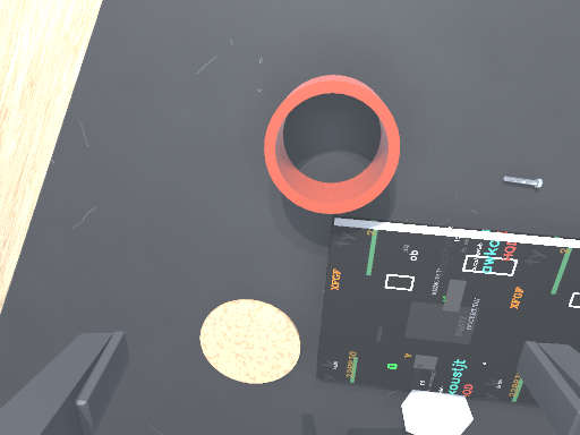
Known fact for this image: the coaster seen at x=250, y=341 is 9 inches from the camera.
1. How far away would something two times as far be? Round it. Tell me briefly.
That comes to 18 inches.
